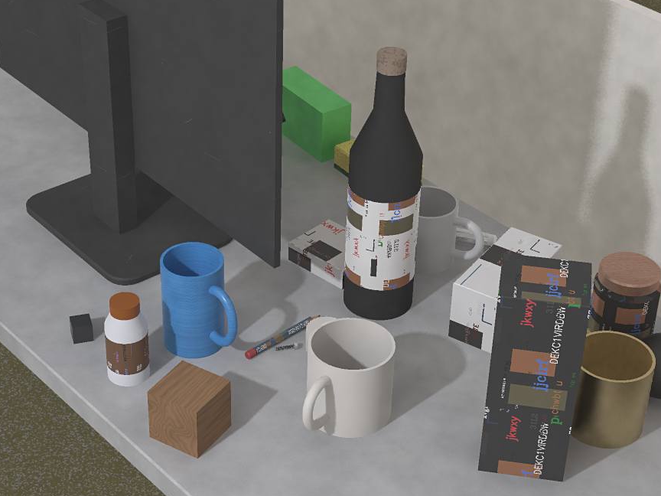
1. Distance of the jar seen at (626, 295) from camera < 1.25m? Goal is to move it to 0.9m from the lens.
no
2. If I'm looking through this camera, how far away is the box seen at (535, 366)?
roughly 1.32m
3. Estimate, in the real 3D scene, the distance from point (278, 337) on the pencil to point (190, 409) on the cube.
roughly 0.2m
